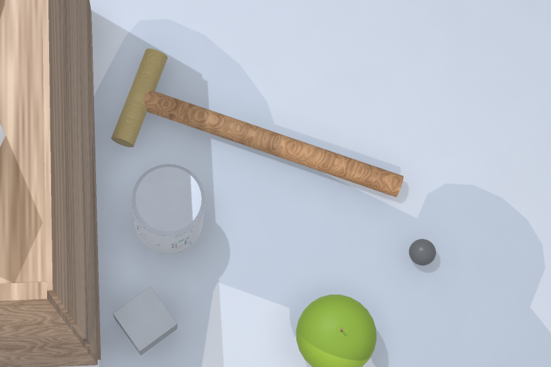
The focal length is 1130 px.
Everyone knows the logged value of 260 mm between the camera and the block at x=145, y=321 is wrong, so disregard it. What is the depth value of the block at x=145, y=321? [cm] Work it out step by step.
Physical span: about 4.8 cm
Endpoints: (126, 334), (165, 306)
Span in pixels = sqrt((165 - 126)^2 + (334 - 306)^2) = 48 px
Distance from the camera = focal length * physical span / span in pixels = 1130 * 4.8 / 48 = 113.0 cm
